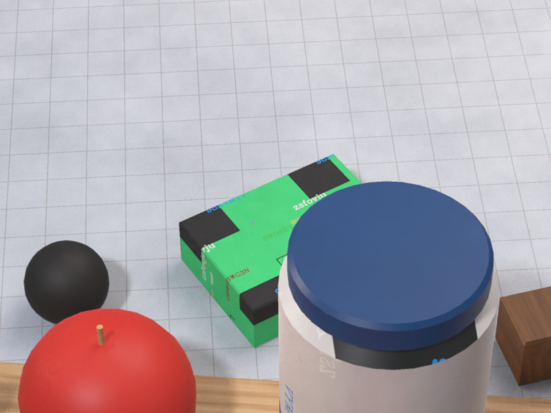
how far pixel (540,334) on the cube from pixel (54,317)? 22 cm
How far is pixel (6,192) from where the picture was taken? 91 cm
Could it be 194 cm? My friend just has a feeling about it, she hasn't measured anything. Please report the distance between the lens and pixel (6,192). 91 cm
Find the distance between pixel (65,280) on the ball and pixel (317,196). 13 cm
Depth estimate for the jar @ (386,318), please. 66 cm
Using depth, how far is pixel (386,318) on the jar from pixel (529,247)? 24 cm
